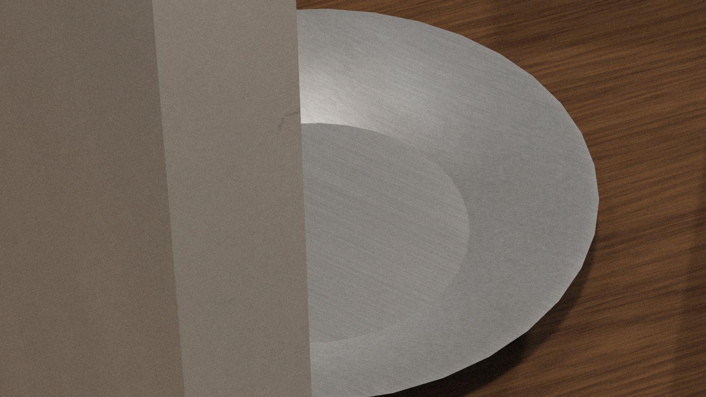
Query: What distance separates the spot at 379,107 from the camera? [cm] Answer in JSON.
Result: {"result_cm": 76}
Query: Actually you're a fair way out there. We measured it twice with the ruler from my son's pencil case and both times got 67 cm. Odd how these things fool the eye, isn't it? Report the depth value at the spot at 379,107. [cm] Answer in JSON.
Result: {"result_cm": 67}
